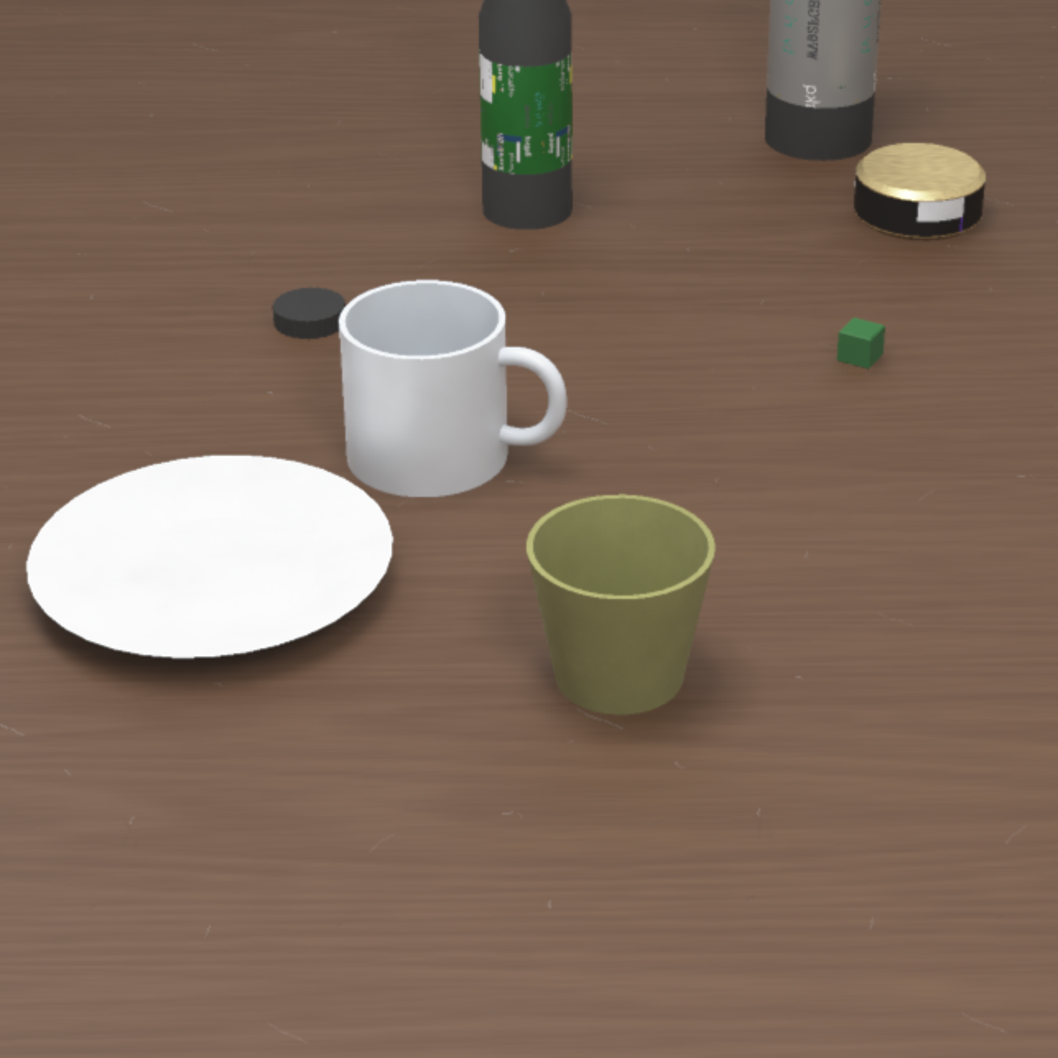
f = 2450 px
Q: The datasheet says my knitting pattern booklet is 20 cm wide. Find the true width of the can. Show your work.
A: Distance from the camera ≈ 159.9 cm
Opposite edges: (854, 191), (983, 191)
Apparent size = 983 − 854 = 129 px
Real size = distance from the camera × apparent size ÷ focal length = 159.9 × 129 ÷ 2450 = 8.4 cm
